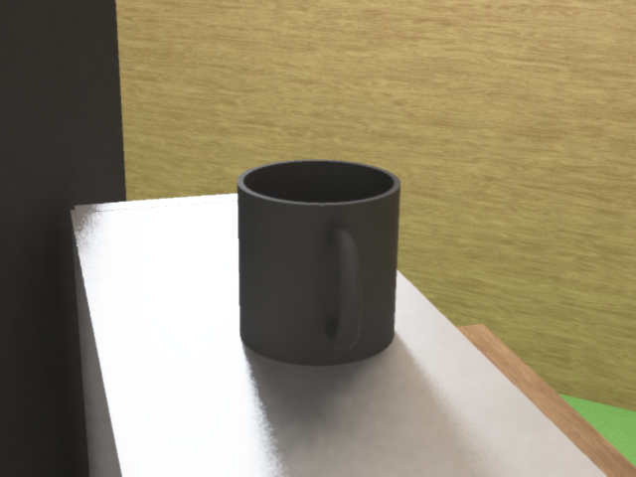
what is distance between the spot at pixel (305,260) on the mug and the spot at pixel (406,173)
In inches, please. 105 inches
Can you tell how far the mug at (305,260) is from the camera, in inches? 18 inches
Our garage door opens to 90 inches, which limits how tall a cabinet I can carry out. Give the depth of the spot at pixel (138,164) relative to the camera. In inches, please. 142 inches
